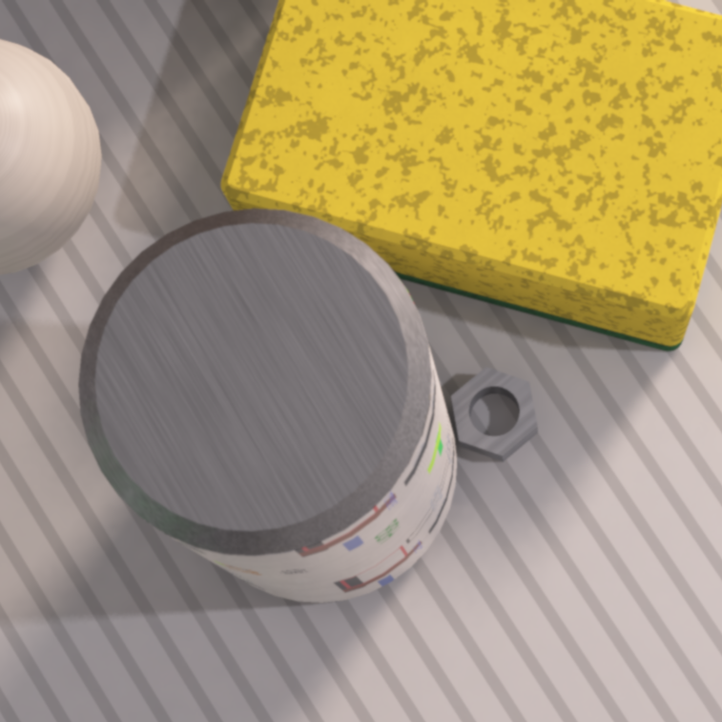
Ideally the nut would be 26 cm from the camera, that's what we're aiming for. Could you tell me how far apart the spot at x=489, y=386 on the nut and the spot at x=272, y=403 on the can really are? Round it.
12 cm.

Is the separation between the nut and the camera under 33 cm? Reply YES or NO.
NO.

